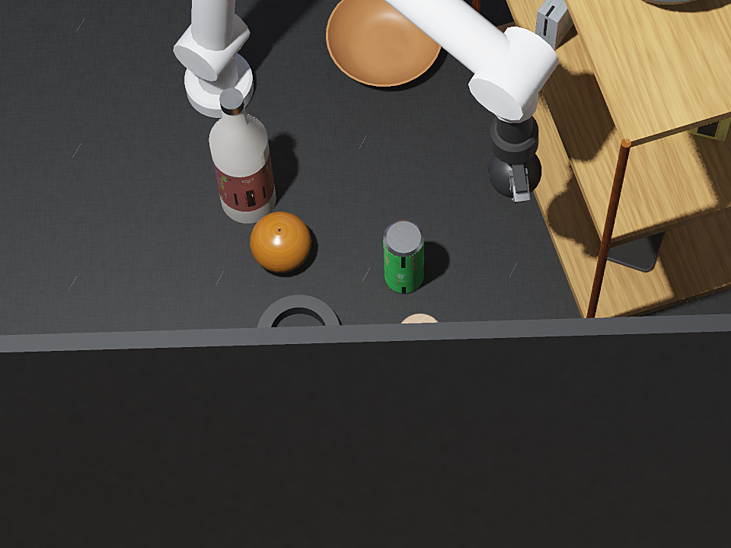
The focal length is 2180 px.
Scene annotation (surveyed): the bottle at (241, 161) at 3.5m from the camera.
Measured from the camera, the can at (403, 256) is 3.51m away.
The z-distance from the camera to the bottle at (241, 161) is 3.5m.
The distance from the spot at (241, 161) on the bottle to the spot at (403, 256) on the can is 0.3m.
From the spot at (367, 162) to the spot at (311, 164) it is 0.1m.
